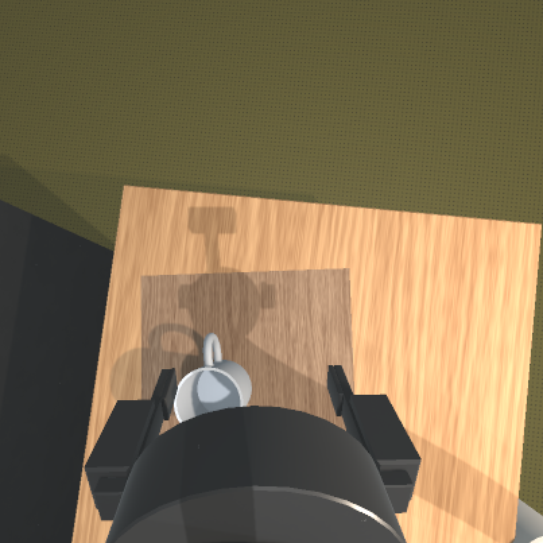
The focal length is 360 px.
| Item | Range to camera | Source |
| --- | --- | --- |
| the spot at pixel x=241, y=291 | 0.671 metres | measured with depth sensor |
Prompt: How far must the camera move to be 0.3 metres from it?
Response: 0.371 metres.

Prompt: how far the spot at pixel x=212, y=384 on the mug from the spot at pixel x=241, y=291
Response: Approximately 0.179 metres.

